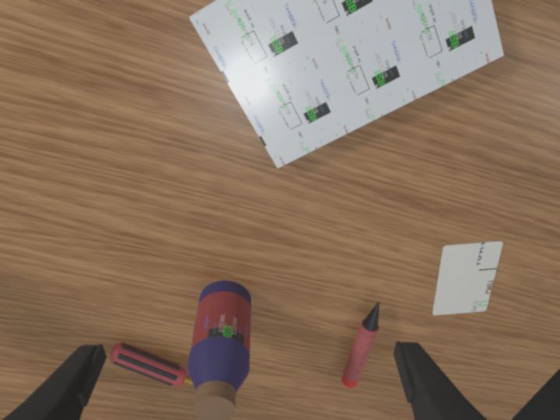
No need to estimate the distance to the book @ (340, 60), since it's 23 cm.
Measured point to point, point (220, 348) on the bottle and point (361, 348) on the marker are 14 cm apart.
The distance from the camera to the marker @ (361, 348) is 34 cm.
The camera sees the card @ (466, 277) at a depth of 33 cm.
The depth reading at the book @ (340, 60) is 23 cm.
